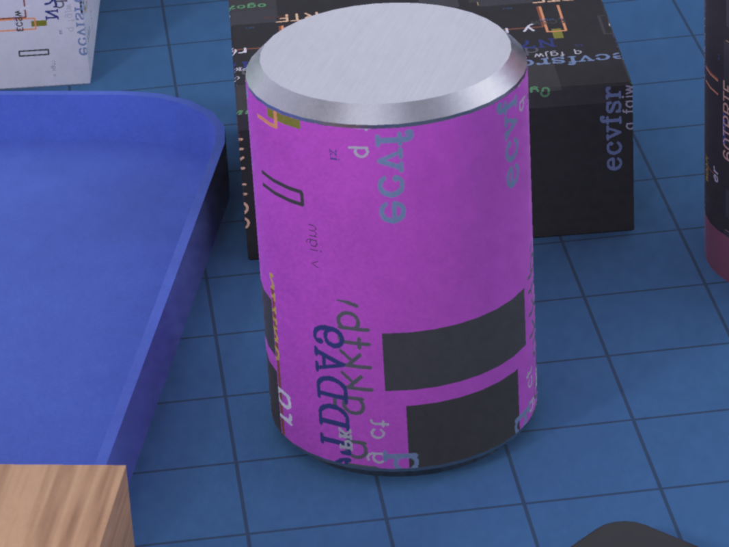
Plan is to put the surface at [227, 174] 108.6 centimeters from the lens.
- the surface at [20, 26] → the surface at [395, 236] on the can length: 30.7 centimeters
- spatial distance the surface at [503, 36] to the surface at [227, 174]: 19.5 centimeters
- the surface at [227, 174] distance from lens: 96.5 centimeters
